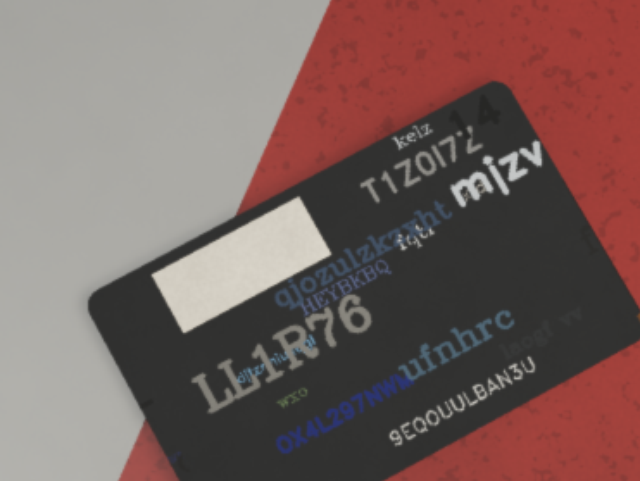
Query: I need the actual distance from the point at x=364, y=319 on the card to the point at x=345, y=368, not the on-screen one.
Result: 0.9 cm
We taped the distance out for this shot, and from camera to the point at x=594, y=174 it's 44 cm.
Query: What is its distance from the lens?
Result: 44 cm
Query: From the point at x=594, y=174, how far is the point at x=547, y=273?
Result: 2.1 cm
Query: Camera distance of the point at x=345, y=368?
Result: 43 cm
